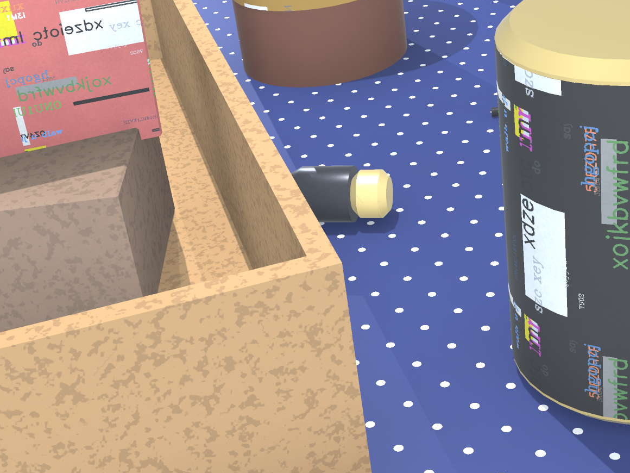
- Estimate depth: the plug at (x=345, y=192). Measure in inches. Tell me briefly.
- It's 16.9 inches away.
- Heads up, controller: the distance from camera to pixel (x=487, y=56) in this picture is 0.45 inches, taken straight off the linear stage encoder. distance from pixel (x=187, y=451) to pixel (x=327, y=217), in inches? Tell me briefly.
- ~6.5 inches
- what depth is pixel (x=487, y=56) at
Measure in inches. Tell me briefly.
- I think there's been a mix-up: it looks like 22.6 inches, not 0.45 inches.
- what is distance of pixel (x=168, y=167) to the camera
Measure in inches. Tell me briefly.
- Approximately 19.8 inches.
